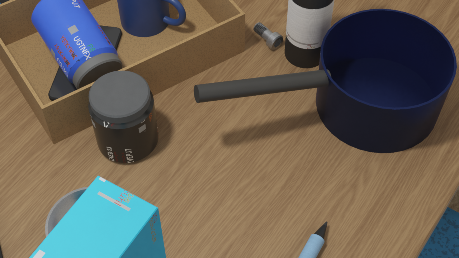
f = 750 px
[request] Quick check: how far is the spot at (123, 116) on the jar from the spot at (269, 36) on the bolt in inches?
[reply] 11.2 in.
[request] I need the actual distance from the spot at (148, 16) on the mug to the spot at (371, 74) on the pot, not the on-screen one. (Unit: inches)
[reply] 12.7 in.
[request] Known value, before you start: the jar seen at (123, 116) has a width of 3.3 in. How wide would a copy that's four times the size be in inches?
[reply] 13.2 in.
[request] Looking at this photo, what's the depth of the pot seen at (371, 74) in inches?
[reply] 44.1 in.
